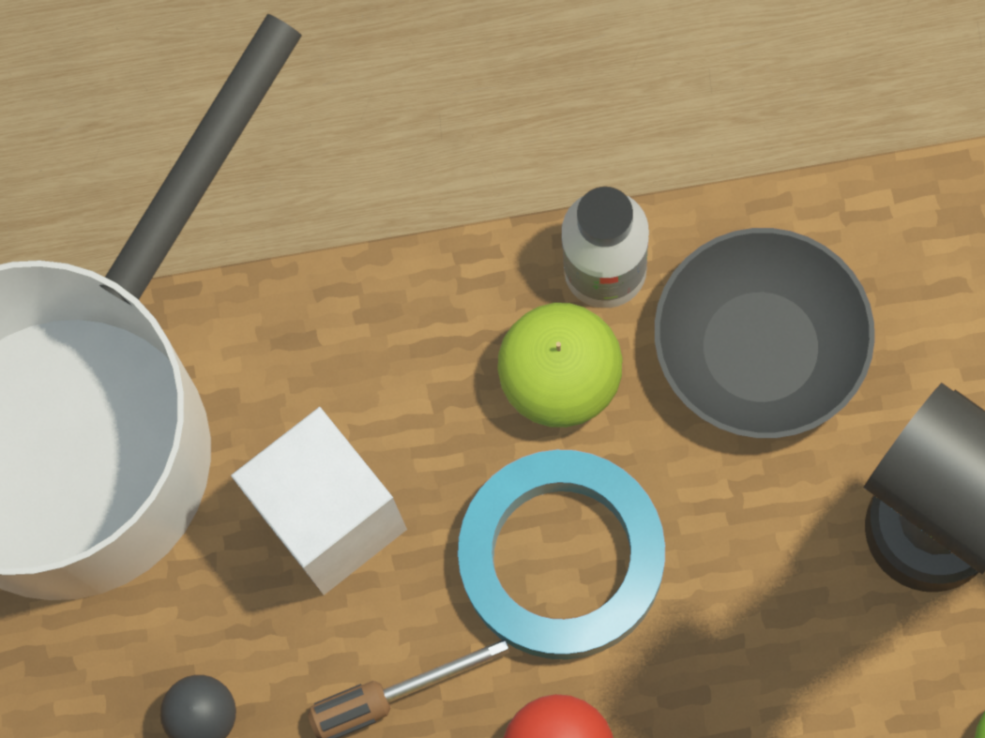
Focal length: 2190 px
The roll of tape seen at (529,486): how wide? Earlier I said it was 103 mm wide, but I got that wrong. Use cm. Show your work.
Distance from the camera: about 118.9 cm
Opposite edges: (459, 554), (663, 554)
Apparent size = 663 - 459 = 204 px
Real size = distance from the camera * apparent size / focal length = 118.9 * 204 / 2190 = 11.1 cm
